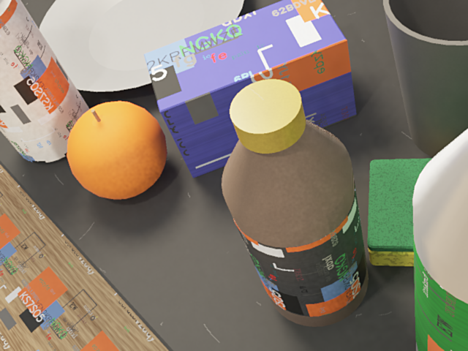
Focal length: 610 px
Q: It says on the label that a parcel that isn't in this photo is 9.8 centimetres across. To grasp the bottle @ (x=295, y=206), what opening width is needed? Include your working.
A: Depth ≈ 28.4 cm
Opposite edges: (231, 212), (355, 193)
Size in pixels = √((355 − 231)² + (212 − 193)²) = 125 px
Real size = depth × size in pixels / focal length = 28.4 × 125 / 610 = 5.8 cm
